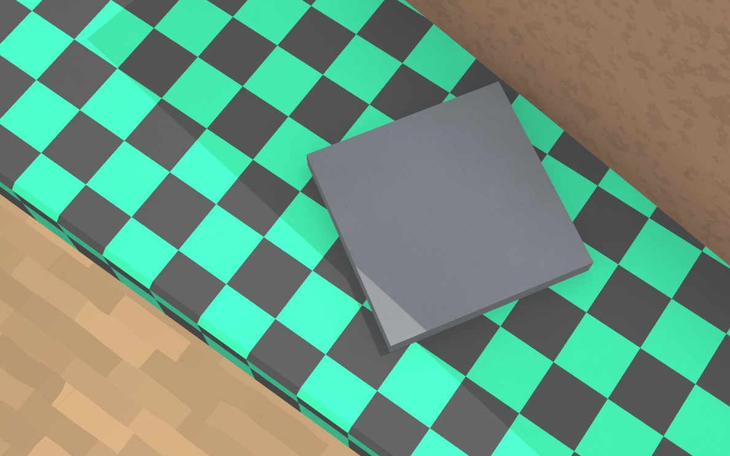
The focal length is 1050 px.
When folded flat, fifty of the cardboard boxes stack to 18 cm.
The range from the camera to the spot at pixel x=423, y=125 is 31 cm.
